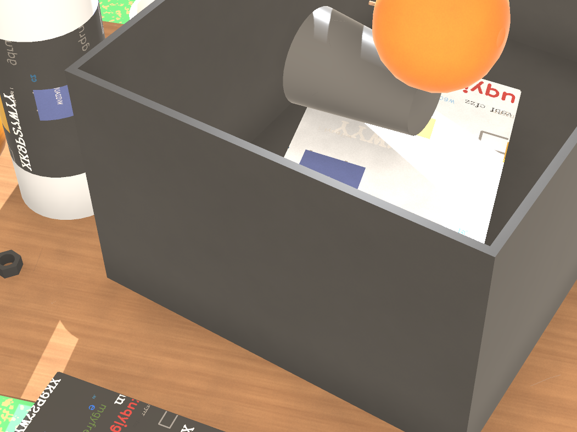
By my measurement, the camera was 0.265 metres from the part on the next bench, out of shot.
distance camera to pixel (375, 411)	0.644 metres.
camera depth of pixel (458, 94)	0.785 metres.
